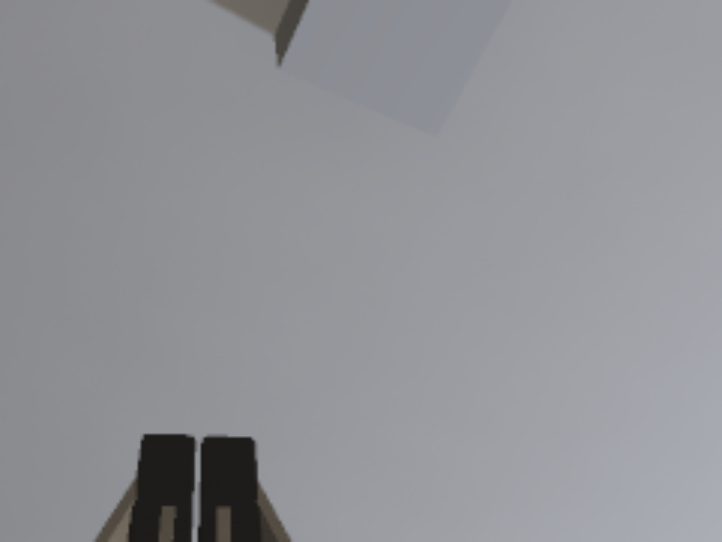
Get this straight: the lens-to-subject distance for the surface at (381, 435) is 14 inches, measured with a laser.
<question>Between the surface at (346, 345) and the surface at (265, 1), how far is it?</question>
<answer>5 inches.</answer>
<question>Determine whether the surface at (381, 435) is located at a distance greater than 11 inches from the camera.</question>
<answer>Yes.</answer>
